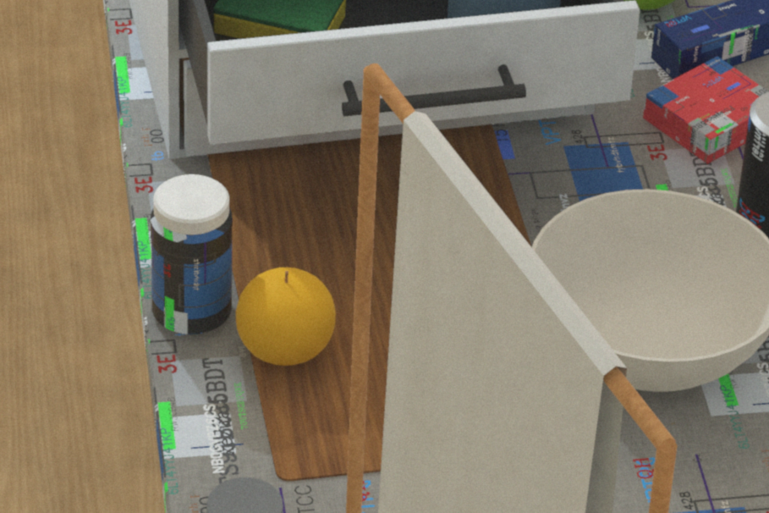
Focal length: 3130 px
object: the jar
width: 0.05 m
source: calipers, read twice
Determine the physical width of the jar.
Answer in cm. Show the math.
Real span: about 5.0 cm (your figure)
So the width is 5.0 cm.
